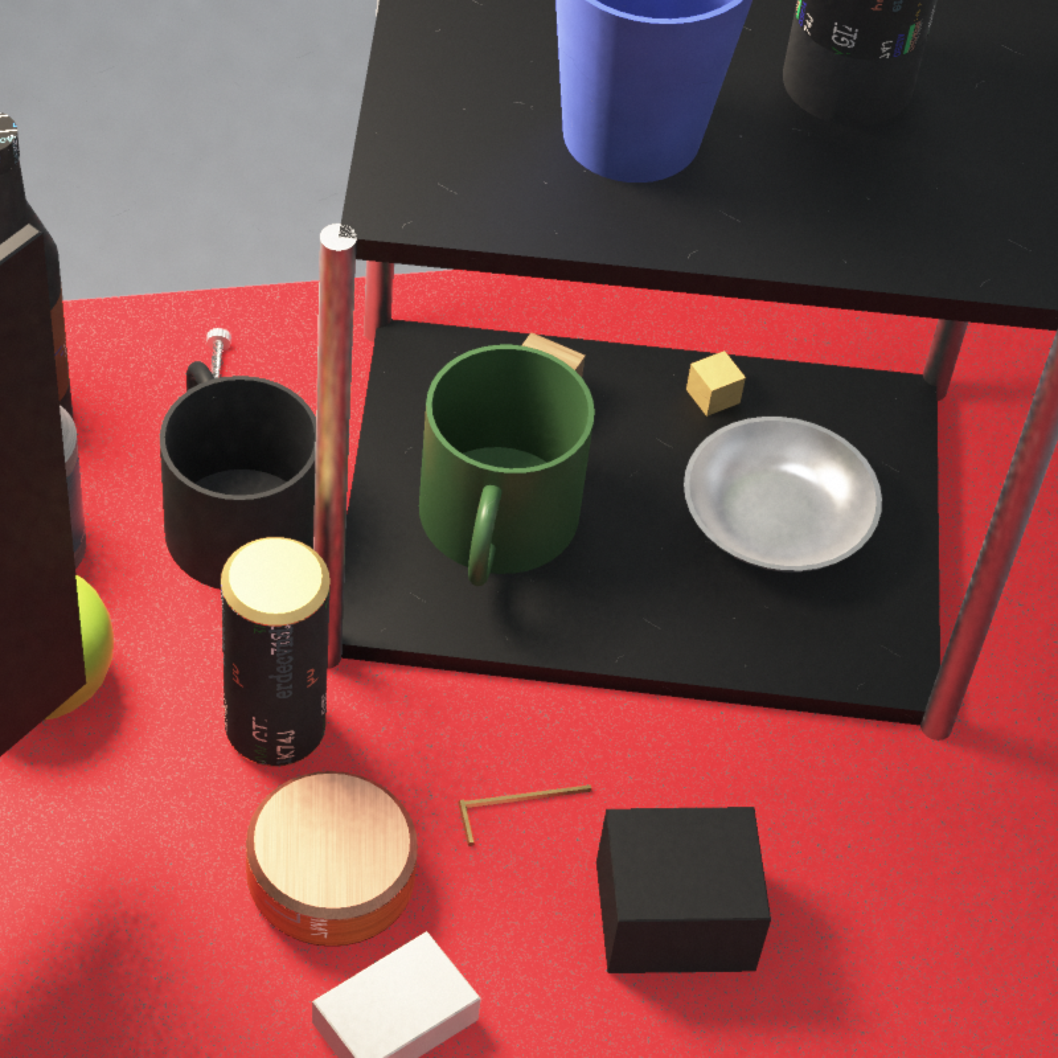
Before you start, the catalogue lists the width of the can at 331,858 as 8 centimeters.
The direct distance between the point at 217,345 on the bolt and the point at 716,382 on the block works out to 28 centimeters.
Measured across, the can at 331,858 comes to 8 centimeters.
